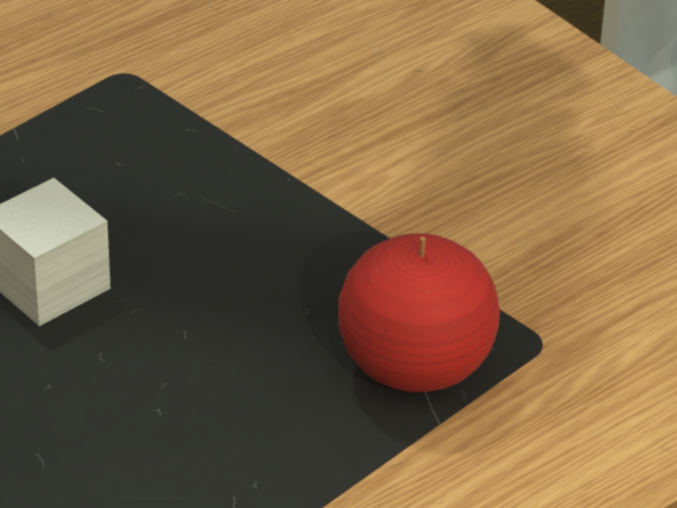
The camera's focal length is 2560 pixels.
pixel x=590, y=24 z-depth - 103 in
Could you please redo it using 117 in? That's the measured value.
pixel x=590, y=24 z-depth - 117 in
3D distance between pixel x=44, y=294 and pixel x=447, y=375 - 9 in
